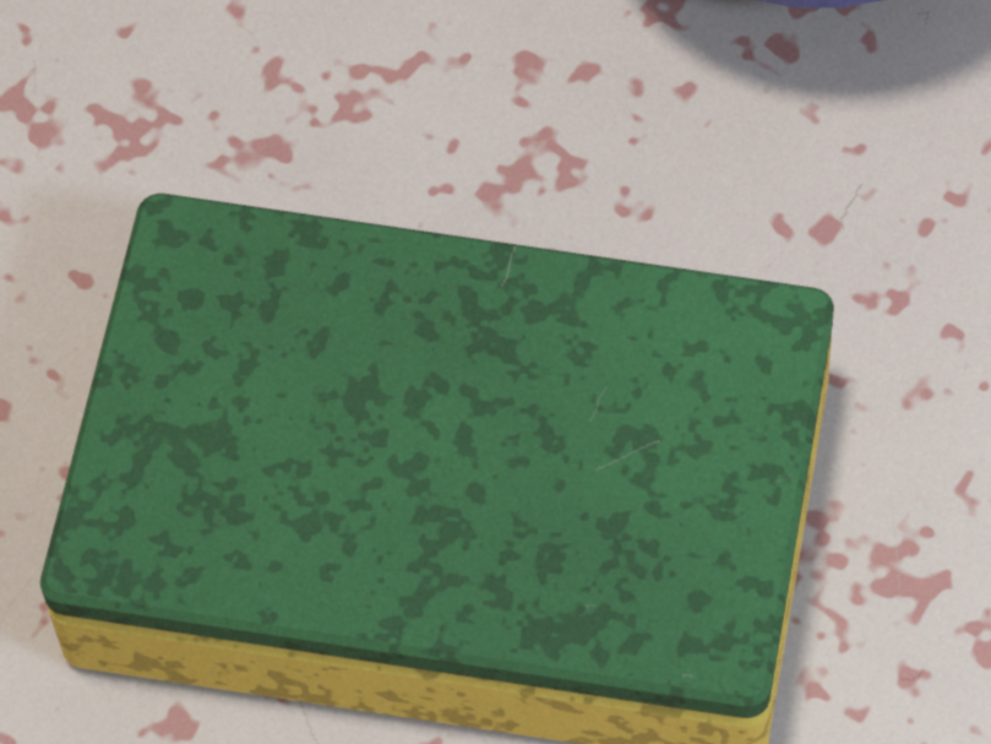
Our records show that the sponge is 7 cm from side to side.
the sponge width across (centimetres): 7
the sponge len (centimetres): 10
